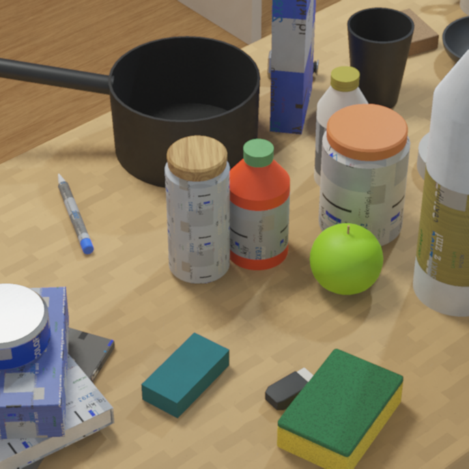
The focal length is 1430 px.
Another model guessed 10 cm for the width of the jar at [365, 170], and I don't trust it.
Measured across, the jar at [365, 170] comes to 9 cm.
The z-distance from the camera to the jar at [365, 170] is 143 cm.
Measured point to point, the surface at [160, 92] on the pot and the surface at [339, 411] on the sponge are 55 cm apart.
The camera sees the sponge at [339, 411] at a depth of 129 cm.
